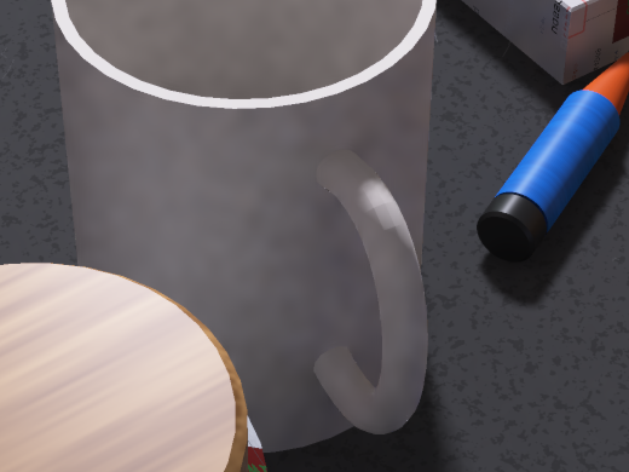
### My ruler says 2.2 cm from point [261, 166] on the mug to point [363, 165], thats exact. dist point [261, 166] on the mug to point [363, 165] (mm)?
22 millimetres

